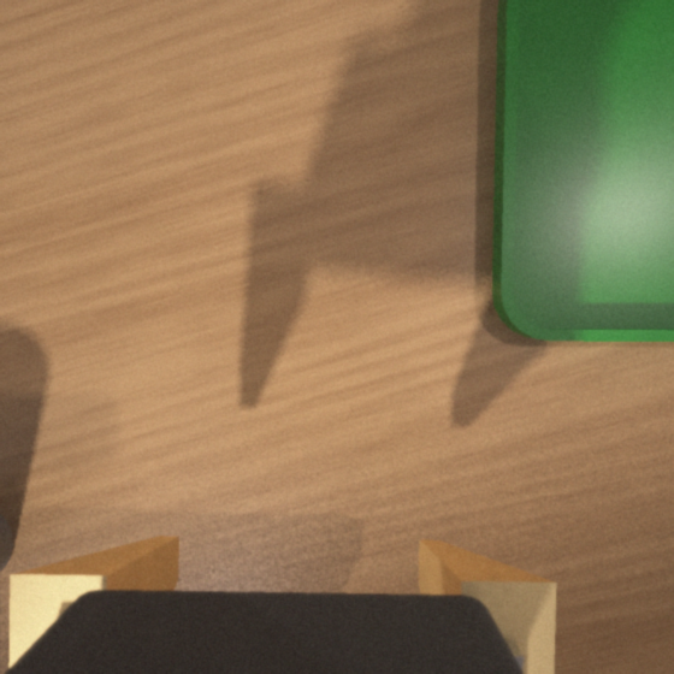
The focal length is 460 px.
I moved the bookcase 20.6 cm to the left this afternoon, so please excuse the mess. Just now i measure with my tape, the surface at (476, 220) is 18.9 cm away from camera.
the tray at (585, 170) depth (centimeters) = 18.3
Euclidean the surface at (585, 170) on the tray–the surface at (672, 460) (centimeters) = 12.5
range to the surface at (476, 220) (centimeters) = 18.9
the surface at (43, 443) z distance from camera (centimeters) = 20.2
